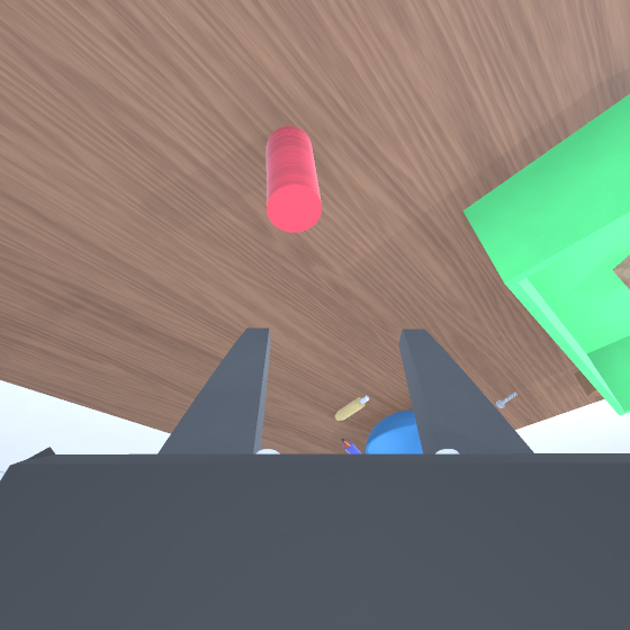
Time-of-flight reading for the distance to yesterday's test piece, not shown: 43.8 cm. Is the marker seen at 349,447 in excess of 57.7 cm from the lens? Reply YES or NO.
NO

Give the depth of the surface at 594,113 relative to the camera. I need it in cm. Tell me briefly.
It's about 20.8 cm away.

